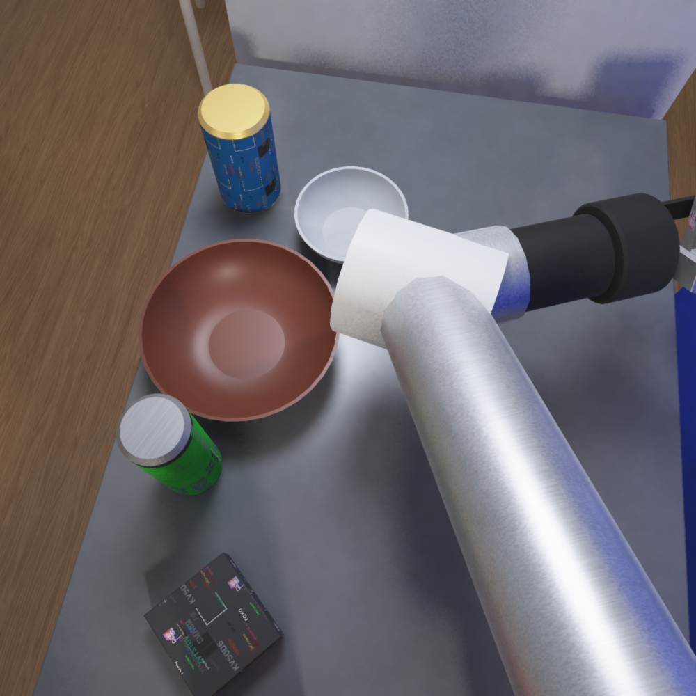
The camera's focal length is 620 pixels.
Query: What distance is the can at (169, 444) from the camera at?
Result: 16.9 inches
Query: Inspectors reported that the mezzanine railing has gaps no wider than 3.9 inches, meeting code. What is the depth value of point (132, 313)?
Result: 60.9 inches
